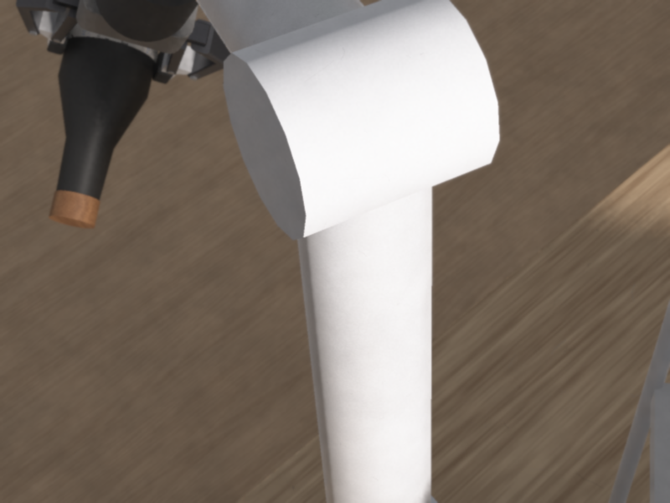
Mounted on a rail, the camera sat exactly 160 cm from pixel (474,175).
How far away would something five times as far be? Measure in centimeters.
That would be 800 cm.
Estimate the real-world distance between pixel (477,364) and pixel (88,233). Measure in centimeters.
Pixel (477,364) and pixel (88,233) are 93.4 cm apart.
